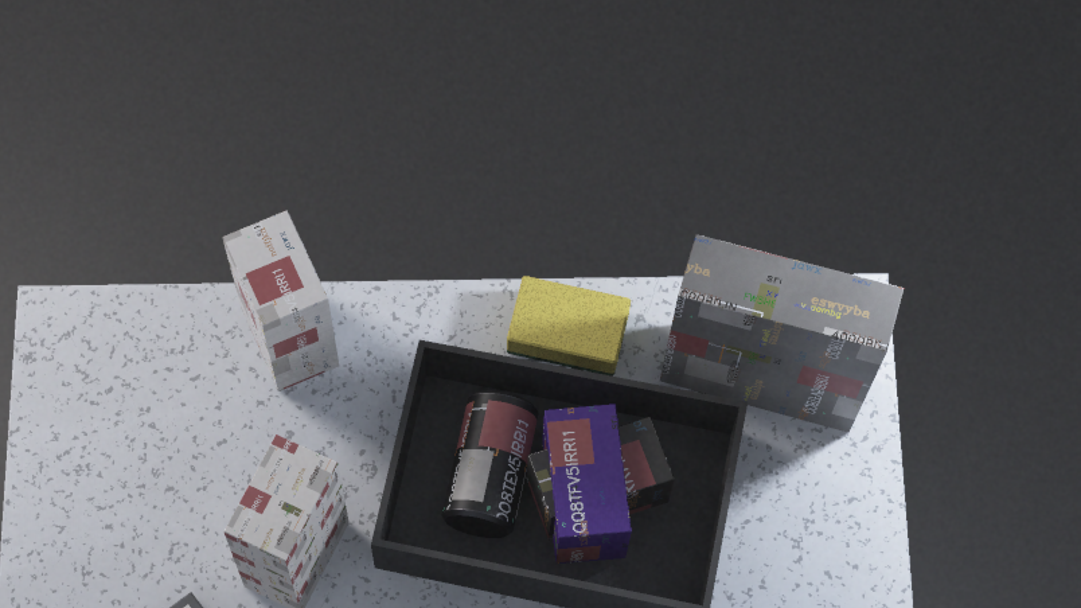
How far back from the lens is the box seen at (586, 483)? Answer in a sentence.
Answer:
The depth is 6.3 ft.
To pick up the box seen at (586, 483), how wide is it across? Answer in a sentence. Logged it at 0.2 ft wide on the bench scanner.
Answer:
I'll go with the given 0.2 ft.
